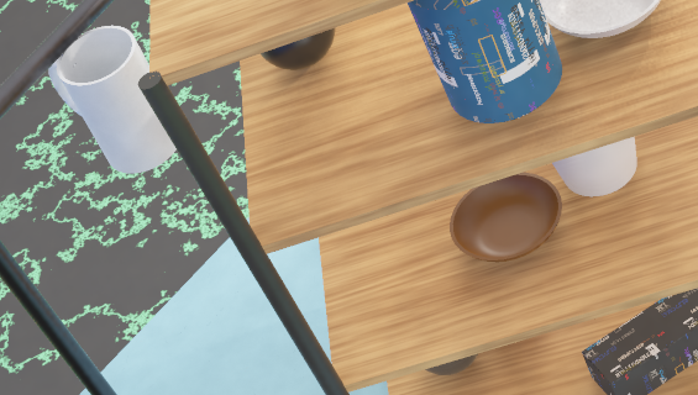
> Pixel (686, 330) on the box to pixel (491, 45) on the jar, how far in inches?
15.3 in
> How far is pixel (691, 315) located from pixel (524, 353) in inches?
6.4 in
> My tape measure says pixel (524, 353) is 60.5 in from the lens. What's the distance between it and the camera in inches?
60.5 in
